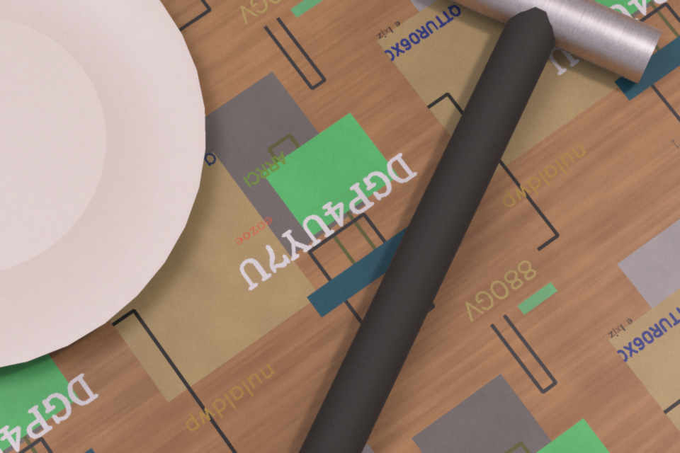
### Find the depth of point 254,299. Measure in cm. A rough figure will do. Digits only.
85

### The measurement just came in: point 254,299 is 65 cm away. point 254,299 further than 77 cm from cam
no

